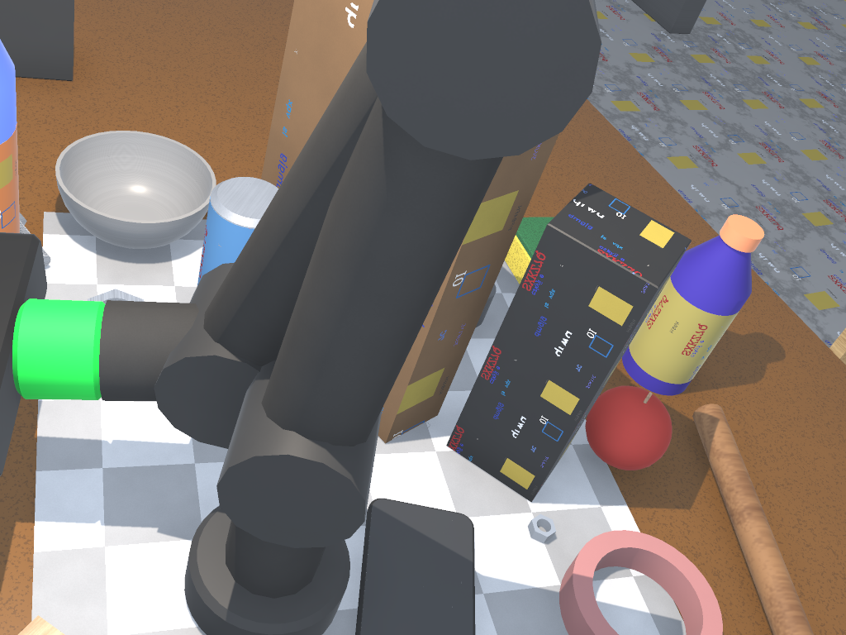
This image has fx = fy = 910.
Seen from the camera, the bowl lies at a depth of 765mm.
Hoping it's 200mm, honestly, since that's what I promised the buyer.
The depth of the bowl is 765mm.
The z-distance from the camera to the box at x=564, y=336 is 562mm.
